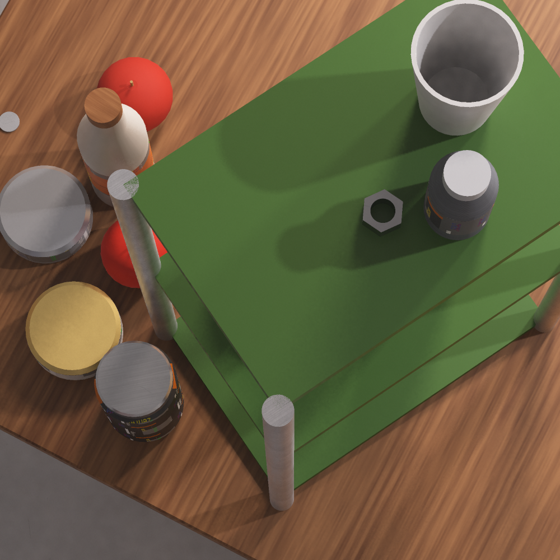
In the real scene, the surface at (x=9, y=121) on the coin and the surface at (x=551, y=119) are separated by 2.3 ft, point to point.
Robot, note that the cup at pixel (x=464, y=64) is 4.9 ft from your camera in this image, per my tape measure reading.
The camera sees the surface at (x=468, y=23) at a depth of 4.7 ft.
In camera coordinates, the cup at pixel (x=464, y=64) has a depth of 4.9 ft.
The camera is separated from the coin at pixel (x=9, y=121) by 6.7 ft.
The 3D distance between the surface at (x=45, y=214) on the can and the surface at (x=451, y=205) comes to 2.2 ft.
